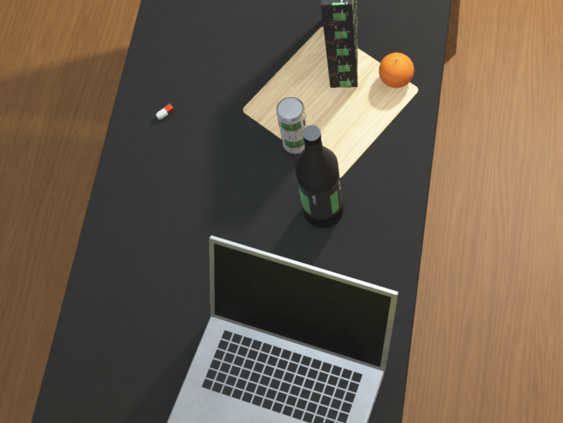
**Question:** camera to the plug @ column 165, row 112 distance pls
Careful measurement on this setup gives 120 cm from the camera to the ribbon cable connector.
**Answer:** Its depth is about 221 cm.

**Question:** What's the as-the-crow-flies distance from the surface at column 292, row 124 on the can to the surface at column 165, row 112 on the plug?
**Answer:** My estimate is 30 cm.

